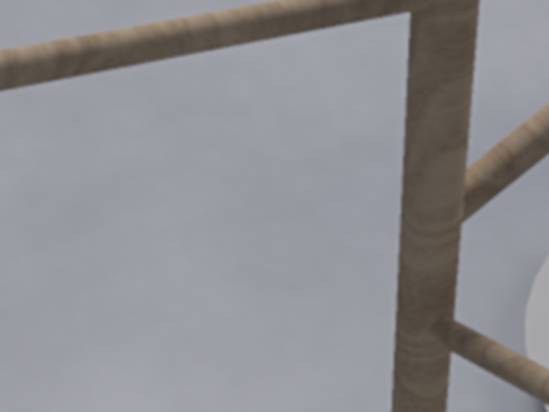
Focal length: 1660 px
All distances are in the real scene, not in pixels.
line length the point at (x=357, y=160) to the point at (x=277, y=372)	13.4 centimetres
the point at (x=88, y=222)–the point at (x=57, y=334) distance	6.7 centimetres
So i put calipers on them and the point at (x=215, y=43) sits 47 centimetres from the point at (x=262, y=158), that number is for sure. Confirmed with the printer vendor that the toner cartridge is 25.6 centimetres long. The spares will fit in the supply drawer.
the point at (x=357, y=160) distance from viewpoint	75.3 centimetres
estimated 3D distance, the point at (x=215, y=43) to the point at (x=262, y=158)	47 centimetres
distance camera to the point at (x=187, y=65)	80.7 centimetres
